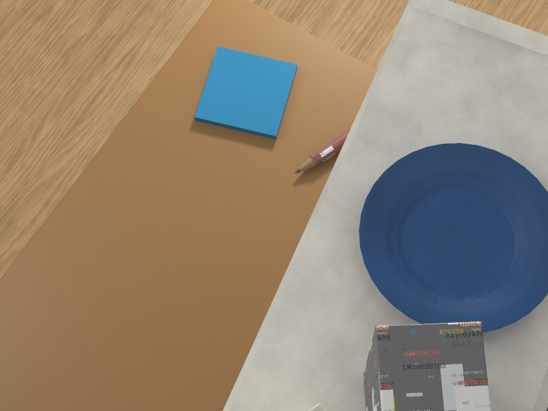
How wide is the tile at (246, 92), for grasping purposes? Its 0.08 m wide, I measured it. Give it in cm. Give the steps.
Physical size ≈ 8.0 cm (as stated)
Answer: 8.0 cm
